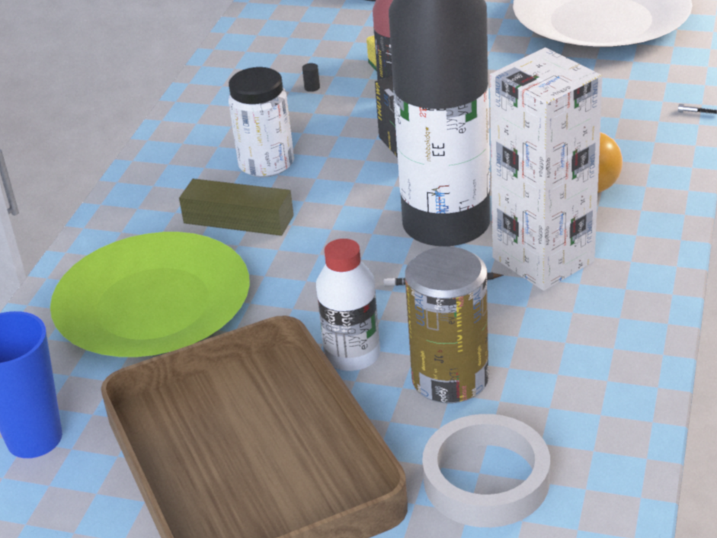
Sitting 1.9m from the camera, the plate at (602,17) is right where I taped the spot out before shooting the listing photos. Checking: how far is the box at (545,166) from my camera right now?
It's 1.339m away.

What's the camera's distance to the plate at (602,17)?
Using the given value, 1.9m.

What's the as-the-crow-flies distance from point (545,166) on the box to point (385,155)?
0.366m

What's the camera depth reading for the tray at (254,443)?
That's 1.282m.

